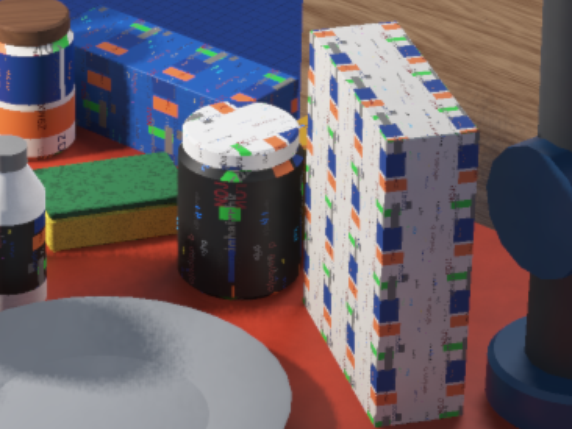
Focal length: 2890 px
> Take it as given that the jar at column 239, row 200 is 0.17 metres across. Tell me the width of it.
0.17 metres
